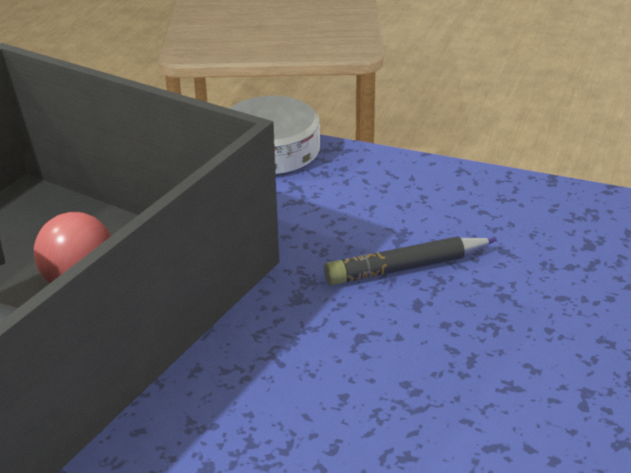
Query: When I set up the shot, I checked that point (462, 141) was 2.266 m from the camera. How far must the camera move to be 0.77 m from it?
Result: 1.496 m
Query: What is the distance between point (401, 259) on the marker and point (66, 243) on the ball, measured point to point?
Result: approx. 0.202 m
